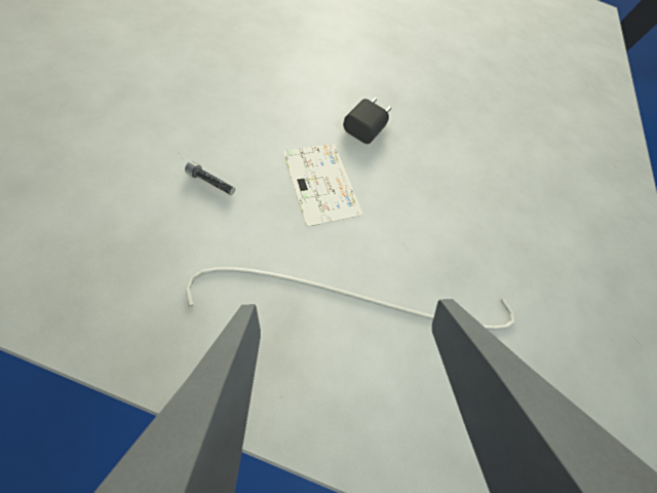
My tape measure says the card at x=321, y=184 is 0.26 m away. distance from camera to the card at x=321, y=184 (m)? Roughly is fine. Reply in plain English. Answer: The depth of the card at x=321, y=184 is 0.26 m.
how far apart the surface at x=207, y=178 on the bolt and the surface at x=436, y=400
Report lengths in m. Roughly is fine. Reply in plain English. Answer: Going straight from the surface at x=207, y=178 on the bolt to the surface at x=436, y=400 covers 0.25 m.
